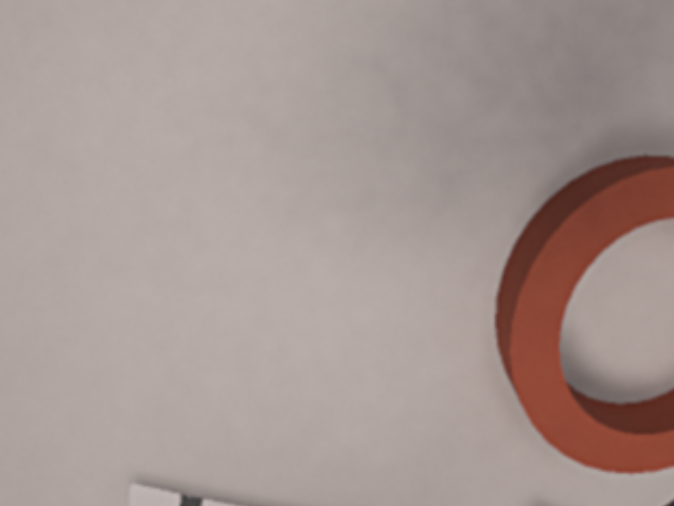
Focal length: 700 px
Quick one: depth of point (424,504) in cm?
25.3 cm
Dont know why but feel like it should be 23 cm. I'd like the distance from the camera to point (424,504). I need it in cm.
25.3 cm
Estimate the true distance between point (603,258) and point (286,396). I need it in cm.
11.9 cm
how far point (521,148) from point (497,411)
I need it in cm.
9.4 cm
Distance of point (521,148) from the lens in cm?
21.6 cm
